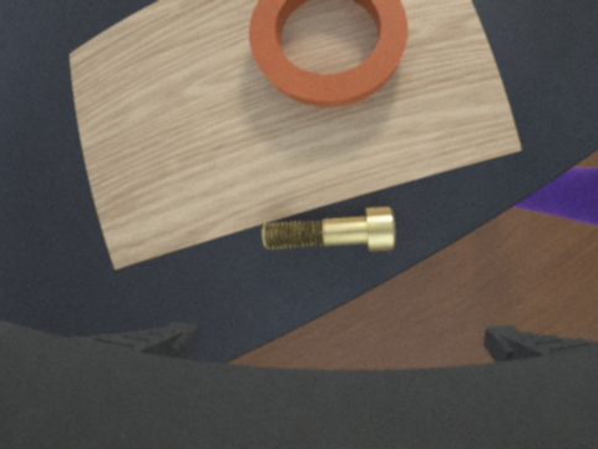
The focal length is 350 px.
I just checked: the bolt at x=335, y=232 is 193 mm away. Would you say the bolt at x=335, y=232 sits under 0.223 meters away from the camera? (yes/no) Yes.
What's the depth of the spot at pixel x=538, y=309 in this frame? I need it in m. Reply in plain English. That's 0.805 meters.
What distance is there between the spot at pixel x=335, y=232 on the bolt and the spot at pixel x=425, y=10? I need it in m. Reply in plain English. 0.152 meters
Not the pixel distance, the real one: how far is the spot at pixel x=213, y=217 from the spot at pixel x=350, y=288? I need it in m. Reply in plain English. 0.098 meters
